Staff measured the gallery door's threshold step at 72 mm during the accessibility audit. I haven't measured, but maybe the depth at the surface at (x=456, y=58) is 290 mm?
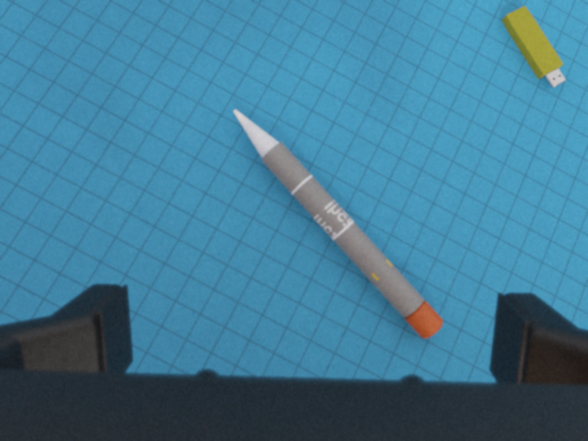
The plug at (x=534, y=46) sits 246 mm from the camera.
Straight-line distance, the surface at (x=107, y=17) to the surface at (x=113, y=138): 55 mm.
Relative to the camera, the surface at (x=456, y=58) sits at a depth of 245 mm.
